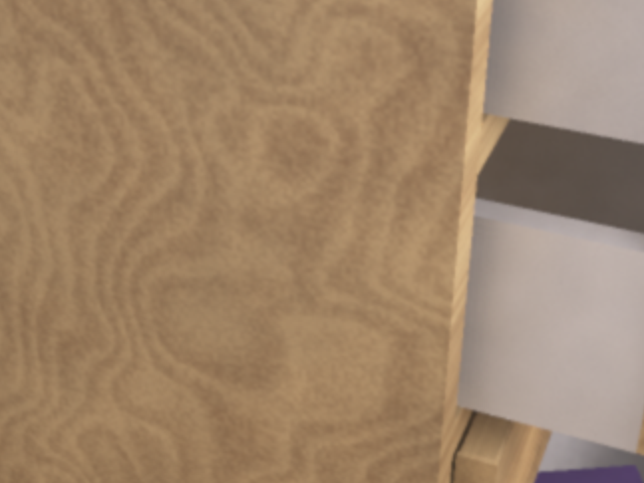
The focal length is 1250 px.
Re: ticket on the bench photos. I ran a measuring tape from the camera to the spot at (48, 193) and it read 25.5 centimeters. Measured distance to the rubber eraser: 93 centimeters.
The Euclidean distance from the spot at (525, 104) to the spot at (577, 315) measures 4.5 centimeters.
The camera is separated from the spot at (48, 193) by 25.5 centimeters.
